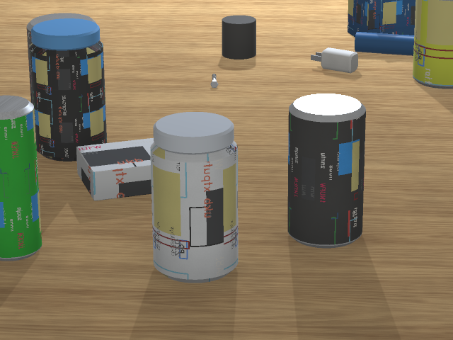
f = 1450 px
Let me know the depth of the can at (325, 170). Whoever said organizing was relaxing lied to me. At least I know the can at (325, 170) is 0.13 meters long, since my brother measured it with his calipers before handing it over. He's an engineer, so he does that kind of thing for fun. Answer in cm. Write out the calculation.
Physical span = 13.0 cm (given)
Edges: (324, 247), (327, 94)
Span in pixels = sqrt((327 - 324)**2 + (247 - 94)**2) = 153 px
Distance = focal length * physical span / span in pixels = 1450 * 13.0 / 153 = 123.2 cm
